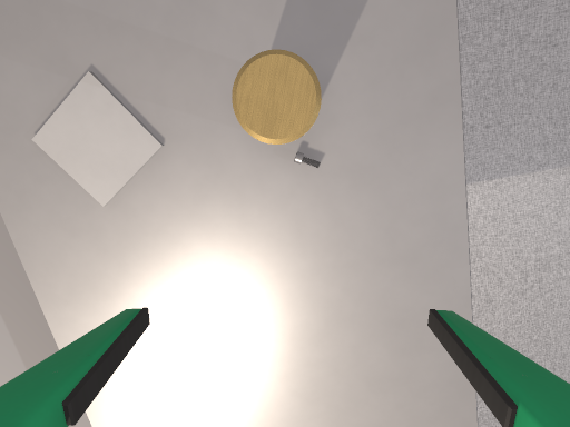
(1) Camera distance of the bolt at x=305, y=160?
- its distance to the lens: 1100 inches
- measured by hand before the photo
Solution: 1100 inches can't be right. It looks like about 13.6 inches.
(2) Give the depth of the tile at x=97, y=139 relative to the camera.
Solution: 13.8 inches.
